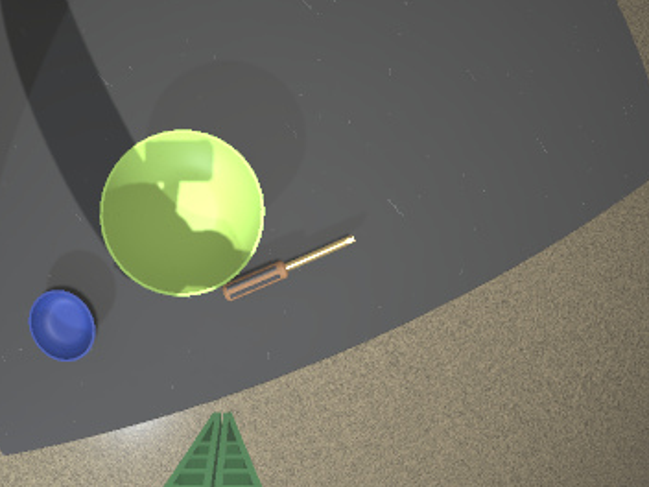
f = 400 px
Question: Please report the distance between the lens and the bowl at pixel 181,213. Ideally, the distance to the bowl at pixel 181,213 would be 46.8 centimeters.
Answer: Relative to the camera, the bowl at pixel 181,213 sits at a depth of 41.3 centimeters.

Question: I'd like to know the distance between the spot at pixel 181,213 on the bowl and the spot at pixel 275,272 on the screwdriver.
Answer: Measured in 3D, the distance from the spot at pixel 181,213 on the bowl to the spot at pixel 275,272 on the screwdriver is 12.1 centimeters.

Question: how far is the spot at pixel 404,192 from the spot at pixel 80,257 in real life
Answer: The straight-line distance between the spot at pixel 80,257 and the spot at pixel 404,192 is 38.8 centimeters.

